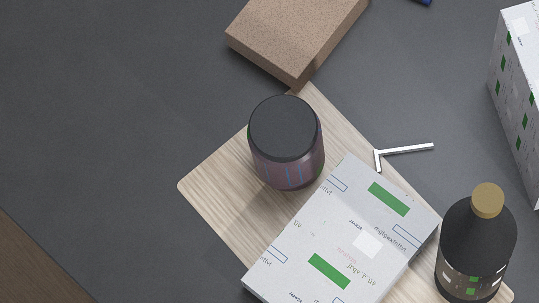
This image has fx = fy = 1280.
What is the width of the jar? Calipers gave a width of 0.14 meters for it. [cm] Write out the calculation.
Actual size: about 14.0 cm, as given
So the width is 14.0 cm.
